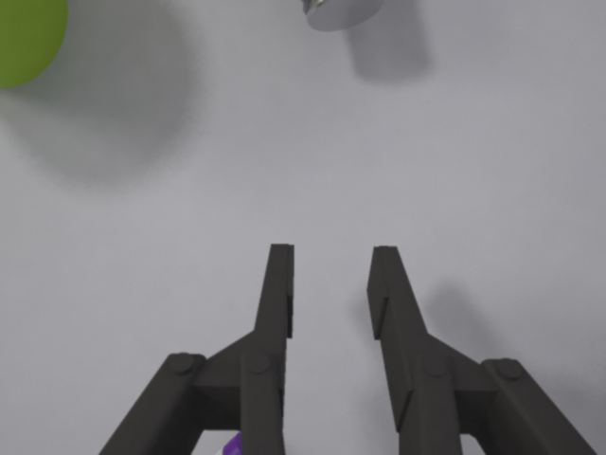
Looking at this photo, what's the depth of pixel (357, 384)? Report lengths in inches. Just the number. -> 6.5
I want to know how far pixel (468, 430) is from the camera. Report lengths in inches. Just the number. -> 3.7
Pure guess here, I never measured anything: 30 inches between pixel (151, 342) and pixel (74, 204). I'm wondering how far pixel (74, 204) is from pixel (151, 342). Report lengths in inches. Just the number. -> 2.6
